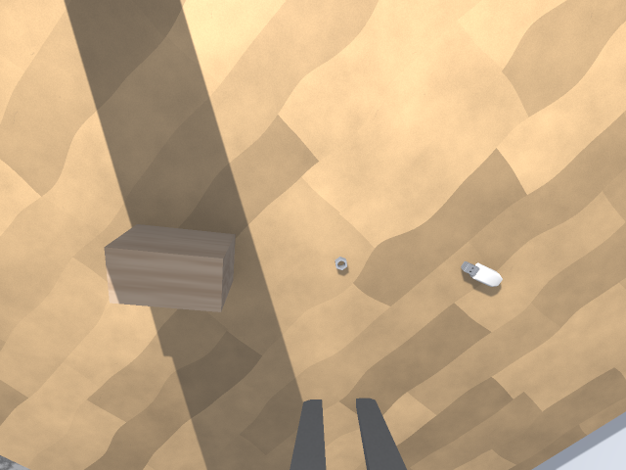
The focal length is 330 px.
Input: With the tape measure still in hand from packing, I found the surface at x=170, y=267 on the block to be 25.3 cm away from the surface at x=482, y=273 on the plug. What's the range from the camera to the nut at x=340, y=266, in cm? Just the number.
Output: 28.6
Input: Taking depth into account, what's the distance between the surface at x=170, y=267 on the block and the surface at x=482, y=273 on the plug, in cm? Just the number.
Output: 25.3
